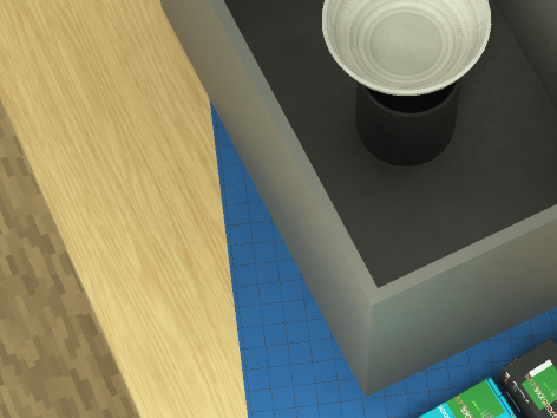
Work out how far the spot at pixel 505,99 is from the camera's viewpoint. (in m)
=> 2
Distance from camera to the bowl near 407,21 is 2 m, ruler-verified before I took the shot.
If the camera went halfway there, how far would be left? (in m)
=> 1
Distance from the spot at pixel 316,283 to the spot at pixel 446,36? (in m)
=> 0.2
